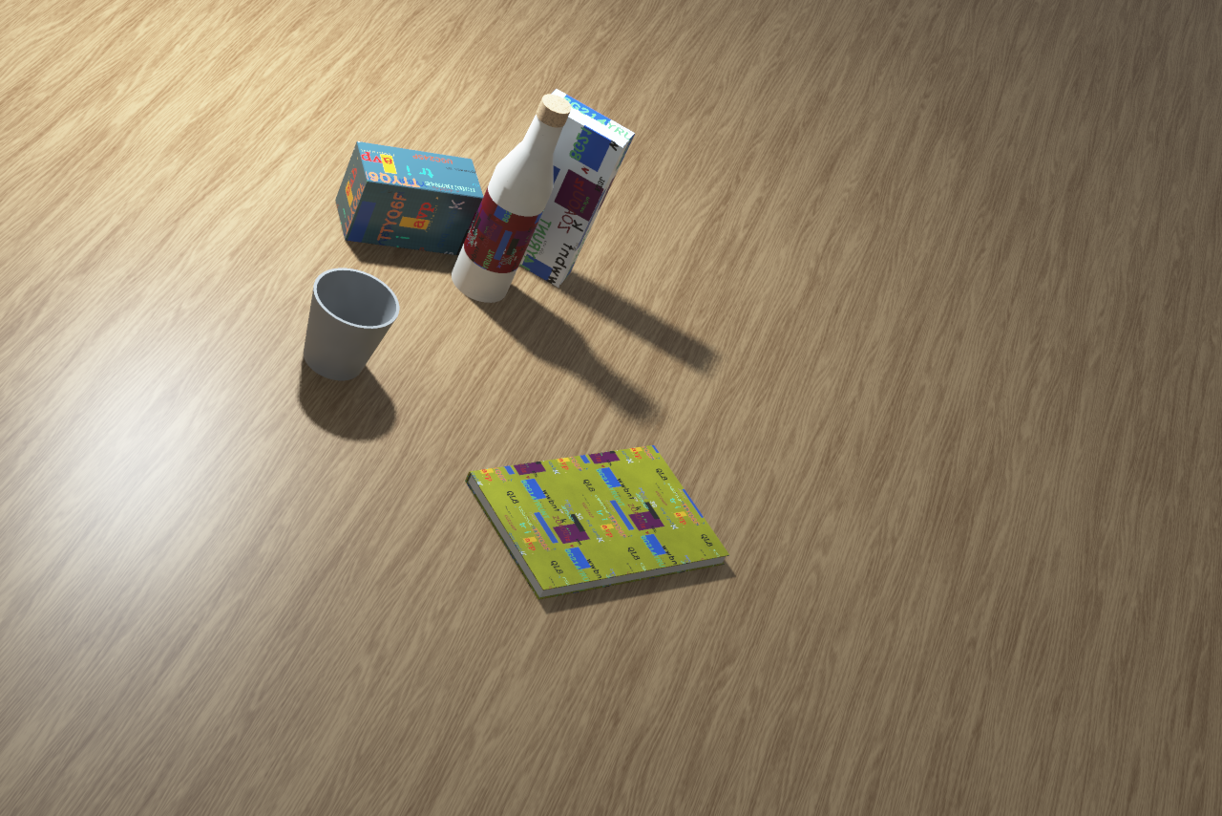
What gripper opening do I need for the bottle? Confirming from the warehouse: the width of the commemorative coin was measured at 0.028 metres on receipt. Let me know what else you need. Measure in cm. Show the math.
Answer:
Depth ≈ 210.5 cm
Edges: (488, 185), (543, 209)
Apparent size = √((543 - 488)² + (209 - 185)²) = 60 px
Focal length ≈ 2150 px
Physical size = depth · apparent size / focal length = 210.5 · 60 / 2150 = 5.9 cm
